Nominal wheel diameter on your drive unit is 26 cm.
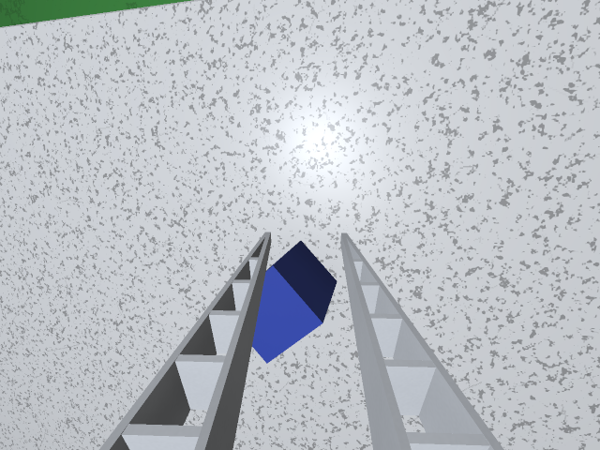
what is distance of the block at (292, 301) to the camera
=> 13.5 cm
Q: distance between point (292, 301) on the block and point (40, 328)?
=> 28.9 cm
